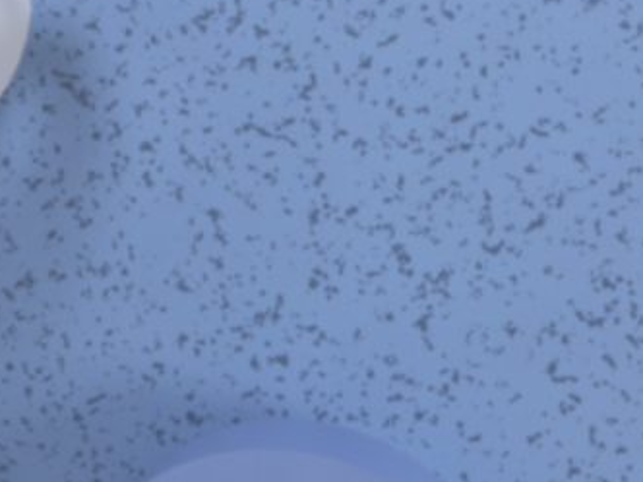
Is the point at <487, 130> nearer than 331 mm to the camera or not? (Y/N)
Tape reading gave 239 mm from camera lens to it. Y
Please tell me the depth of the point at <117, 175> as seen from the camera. 251 mm
